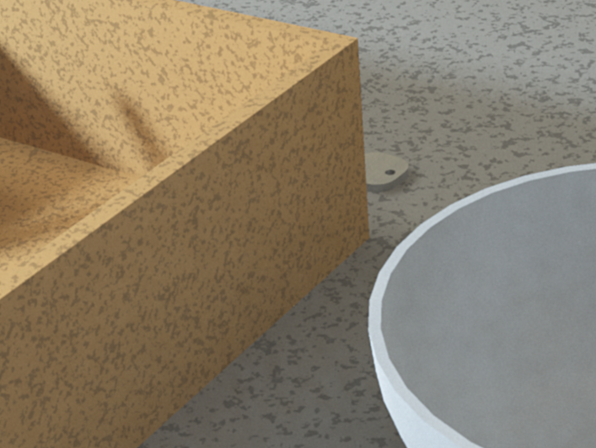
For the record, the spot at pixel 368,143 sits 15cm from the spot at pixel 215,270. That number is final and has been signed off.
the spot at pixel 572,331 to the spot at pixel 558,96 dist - 18.6cm.
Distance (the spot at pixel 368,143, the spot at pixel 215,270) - 15cm.
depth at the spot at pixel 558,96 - 62.5cm.
